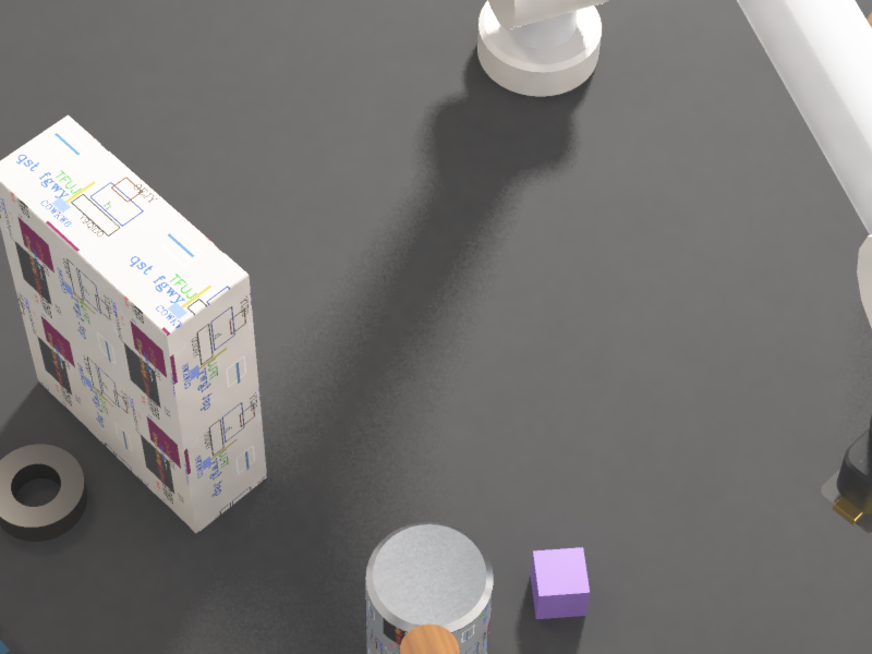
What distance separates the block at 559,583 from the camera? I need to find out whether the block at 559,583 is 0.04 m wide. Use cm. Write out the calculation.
Physical size ~ 3.5 cm
Opposite edges: (532, 585), (587, 581)
Size in the image = sqrt((587 - 532)**2 + (585 - 581)**2) = 55 px
Focal length ~ 2150 px
Distance from the camera = focal length * physical size / size in the image = 2150 * 3.5 / 55 = 136.8 cm
